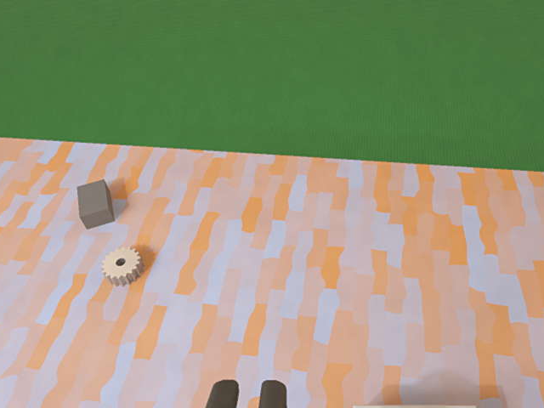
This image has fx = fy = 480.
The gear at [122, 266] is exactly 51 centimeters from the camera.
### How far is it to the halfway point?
25.5 centimeters

